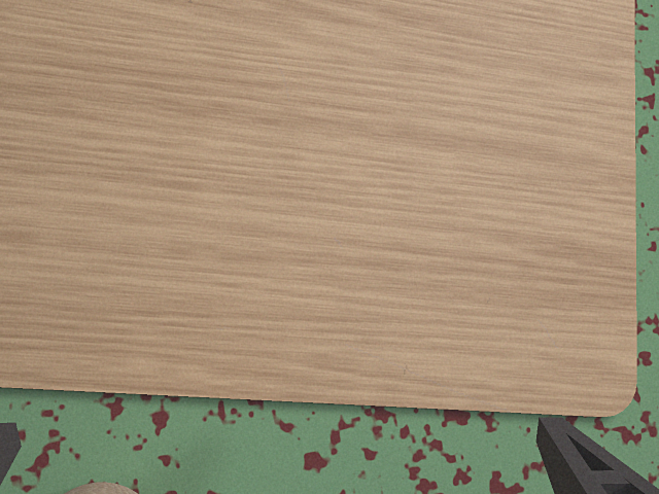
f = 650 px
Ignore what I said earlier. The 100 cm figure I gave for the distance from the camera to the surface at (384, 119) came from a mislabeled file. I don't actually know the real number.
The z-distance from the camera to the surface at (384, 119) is 19 cm.
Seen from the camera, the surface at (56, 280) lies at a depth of 16.6 cm.
